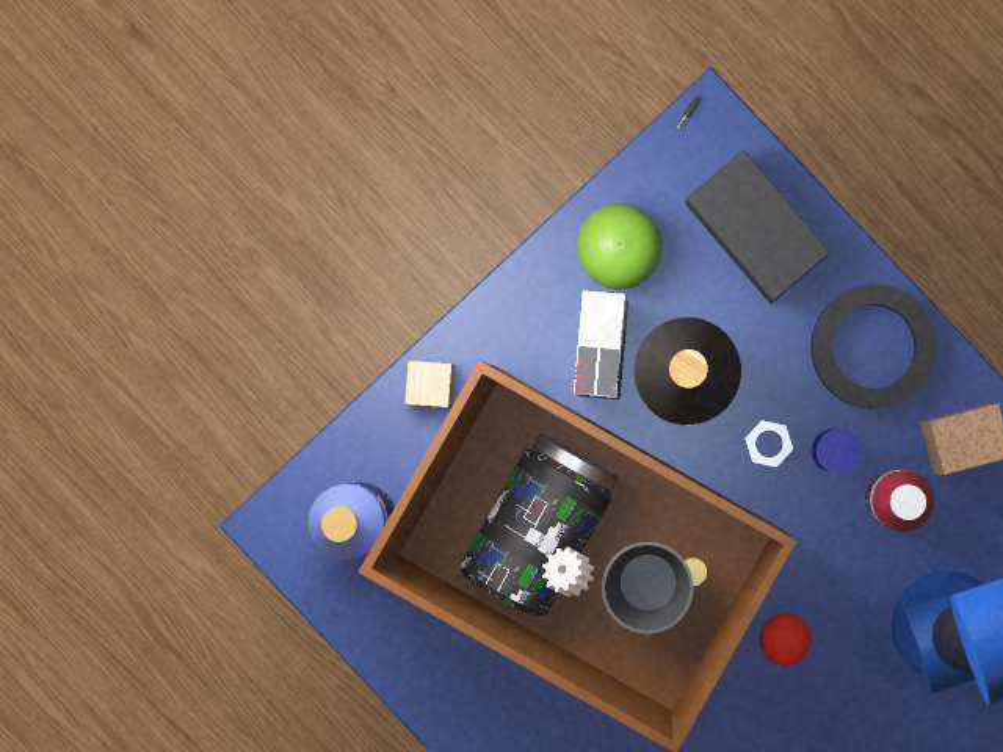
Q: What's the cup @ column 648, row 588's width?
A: Approx. 0.08 m
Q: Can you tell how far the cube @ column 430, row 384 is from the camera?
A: Approx. 2.24 m
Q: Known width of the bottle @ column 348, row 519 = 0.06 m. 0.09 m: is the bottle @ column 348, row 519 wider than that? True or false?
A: False
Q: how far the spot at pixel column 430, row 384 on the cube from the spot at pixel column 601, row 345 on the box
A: Approx. 0.2 m
